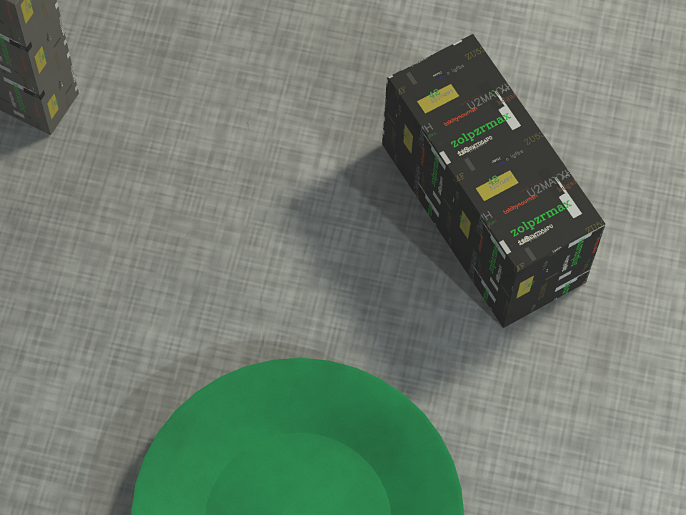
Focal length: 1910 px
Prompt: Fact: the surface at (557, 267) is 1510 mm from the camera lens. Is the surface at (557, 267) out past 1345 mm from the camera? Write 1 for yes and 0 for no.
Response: 1

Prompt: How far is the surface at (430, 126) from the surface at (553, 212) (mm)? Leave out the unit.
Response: 120

